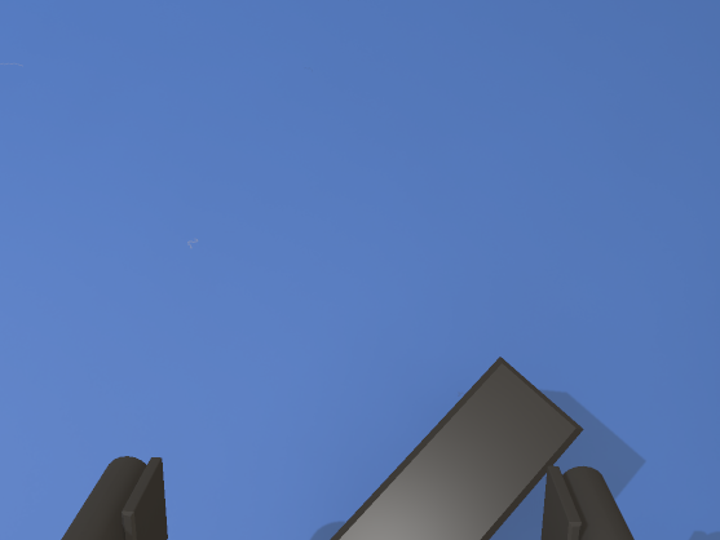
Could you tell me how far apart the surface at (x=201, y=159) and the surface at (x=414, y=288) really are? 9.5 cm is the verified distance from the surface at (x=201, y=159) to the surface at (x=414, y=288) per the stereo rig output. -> 9.5 cm
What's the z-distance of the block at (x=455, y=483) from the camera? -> 21.5 cm
